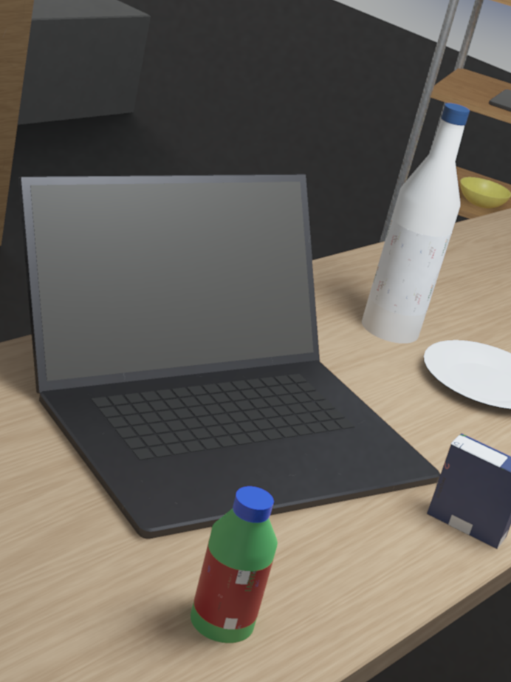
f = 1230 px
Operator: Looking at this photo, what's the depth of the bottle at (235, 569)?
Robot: 96.8 cm
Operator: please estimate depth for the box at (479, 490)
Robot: 119.5 cm
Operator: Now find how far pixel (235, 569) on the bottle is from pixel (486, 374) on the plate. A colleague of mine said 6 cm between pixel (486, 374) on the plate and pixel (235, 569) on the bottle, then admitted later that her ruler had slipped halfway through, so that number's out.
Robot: 65.5 cm
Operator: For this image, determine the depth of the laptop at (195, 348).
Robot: 135.7 cm
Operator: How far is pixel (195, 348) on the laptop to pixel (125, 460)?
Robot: 21.5 cm
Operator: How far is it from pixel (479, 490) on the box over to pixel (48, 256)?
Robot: 49.3 cm
